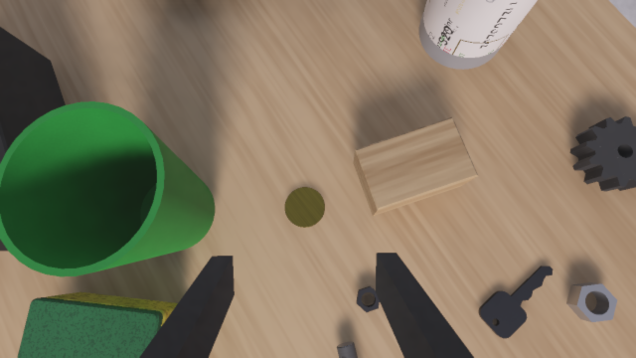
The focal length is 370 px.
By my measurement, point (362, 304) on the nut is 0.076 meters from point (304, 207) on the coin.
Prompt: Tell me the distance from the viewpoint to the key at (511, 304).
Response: about 0.237 meters

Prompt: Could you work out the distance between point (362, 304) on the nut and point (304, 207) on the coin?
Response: 0.076 meters

